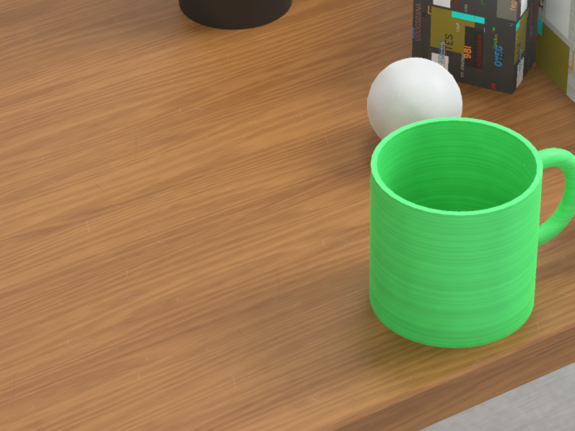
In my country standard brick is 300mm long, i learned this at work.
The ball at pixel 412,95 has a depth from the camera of 1315mm.
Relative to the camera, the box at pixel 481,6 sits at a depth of 1375mm.
